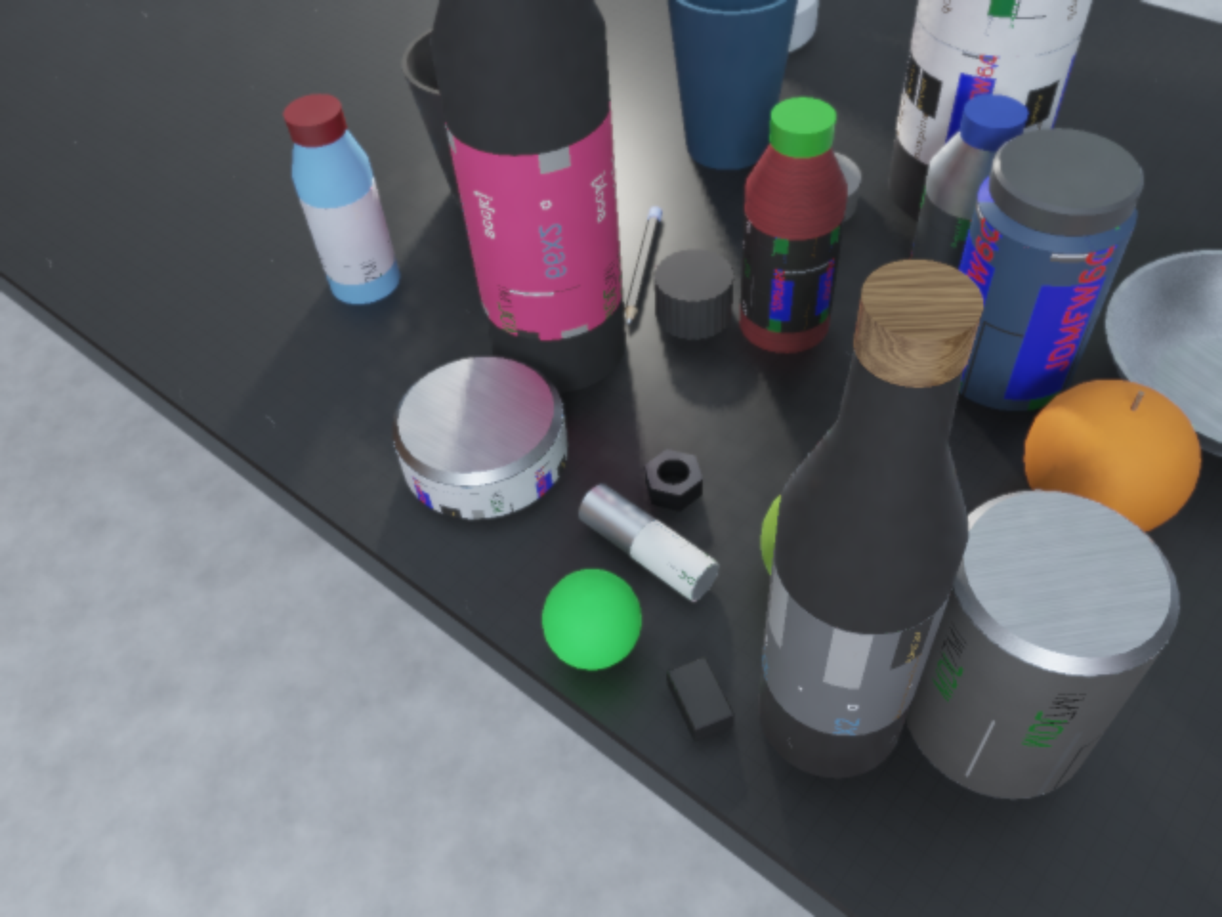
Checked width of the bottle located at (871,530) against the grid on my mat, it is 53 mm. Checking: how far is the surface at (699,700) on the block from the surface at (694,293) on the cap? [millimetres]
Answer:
It comes to 217 mm.
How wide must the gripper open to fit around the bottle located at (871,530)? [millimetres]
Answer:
The stated value is 53 mm.
